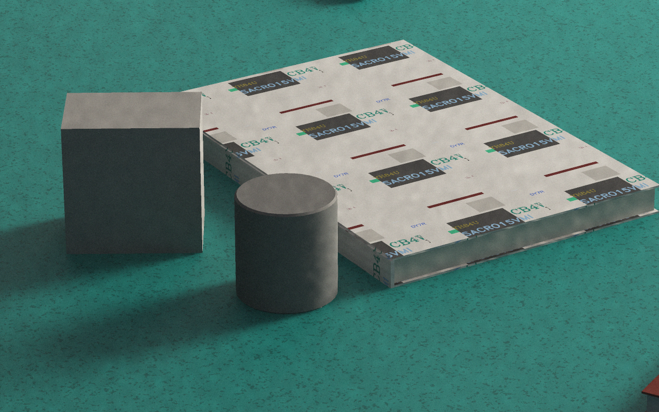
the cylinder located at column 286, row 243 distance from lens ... 1.31 m.
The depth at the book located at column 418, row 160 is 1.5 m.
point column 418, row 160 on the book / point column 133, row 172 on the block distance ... 0.16 m.
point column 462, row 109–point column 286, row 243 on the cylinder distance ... 0.23 m.
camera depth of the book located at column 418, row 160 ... 1.5 m.
